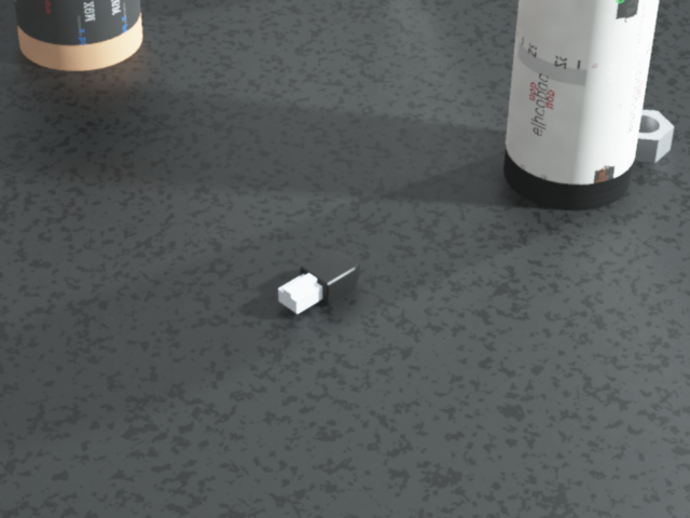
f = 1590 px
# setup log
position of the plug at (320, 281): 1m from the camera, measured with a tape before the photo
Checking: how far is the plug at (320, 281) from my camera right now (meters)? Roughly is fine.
1m
